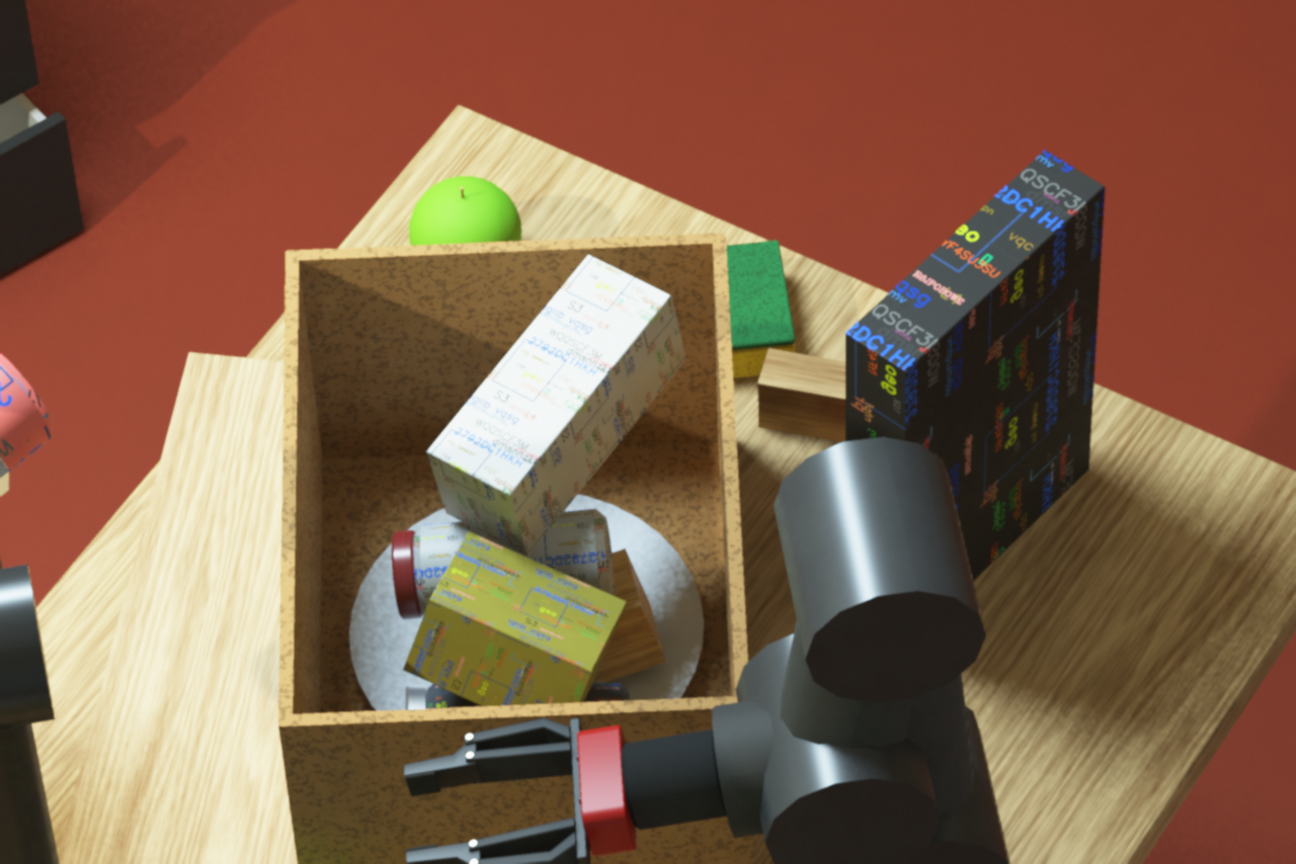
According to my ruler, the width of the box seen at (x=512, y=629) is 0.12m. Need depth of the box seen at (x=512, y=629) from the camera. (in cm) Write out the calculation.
Actual size = 12.0 cm (as stated)
Edge pixels: (431, 598), (596, 672)
Size in the image = √((596 - 431)² + (672 - 598)²) = 181 px
Focal length ≈ 5400 px
Depth = focal length · actual size / size in the image = 5400 · 12.0 / 181 = 358.0 cm
